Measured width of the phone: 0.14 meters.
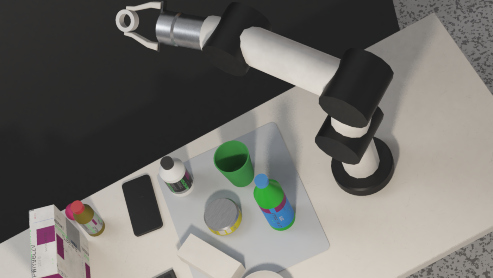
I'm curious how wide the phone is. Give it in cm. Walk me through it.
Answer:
Physical size = 14.0 cm (as stated)
Answer: 14.0 cm
